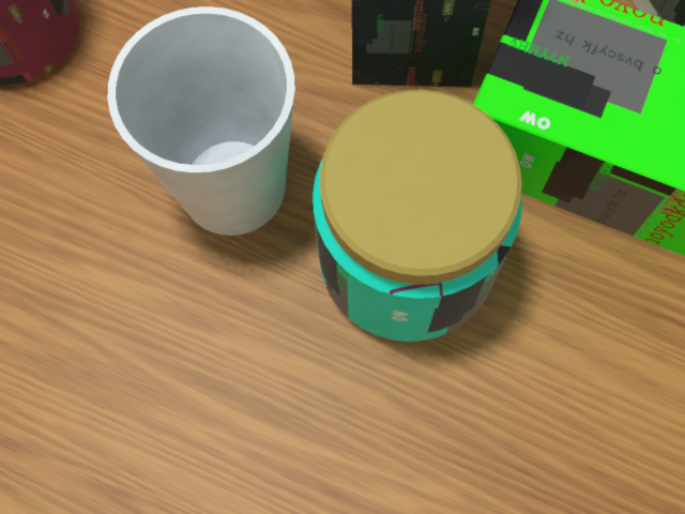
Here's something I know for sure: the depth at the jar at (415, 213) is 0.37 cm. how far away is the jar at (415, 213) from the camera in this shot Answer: 0.37 cm can't be right. It looks like about 34.5 cm.
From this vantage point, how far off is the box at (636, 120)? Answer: Approximately 39.5 cm
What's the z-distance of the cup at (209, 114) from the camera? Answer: Approximately 43.3 cm
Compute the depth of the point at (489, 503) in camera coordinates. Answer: Approximately 40.4 cm
